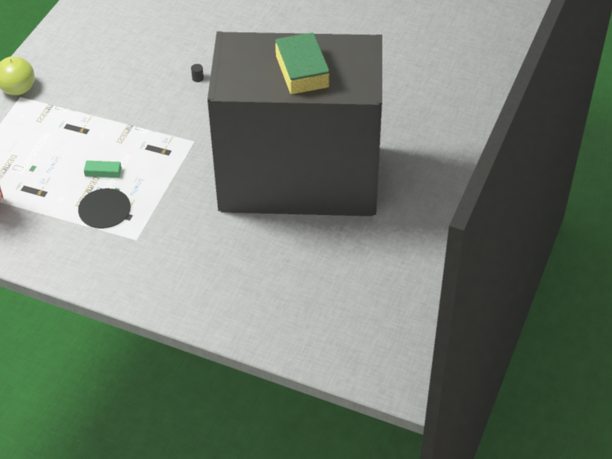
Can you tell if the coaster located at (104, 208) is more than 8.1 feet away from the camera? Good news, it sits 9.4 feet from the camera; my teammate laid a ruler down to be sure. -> Yes.
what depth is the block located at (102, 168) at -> 9.6 feet.
